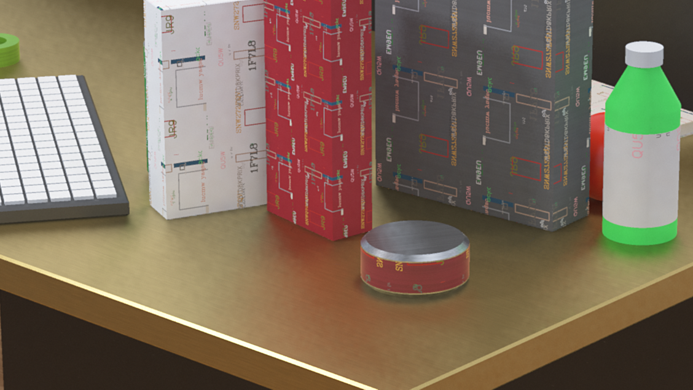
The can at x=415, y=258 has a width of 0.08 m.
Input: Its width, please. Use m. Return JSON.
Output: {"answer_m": 0.08}
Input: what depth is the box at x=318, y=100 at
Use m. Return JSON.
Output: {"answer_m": 2.24}
